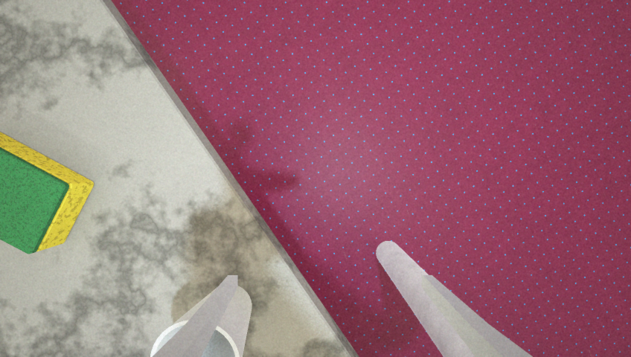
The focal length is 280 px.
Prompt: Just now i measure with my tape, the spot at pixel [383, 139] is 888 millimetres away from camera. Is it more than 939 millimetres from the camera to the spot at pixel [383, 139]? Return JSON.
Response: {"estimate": false}

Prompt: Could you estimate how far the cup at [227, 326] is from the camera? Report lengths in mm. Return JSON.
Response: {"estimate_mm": 184}

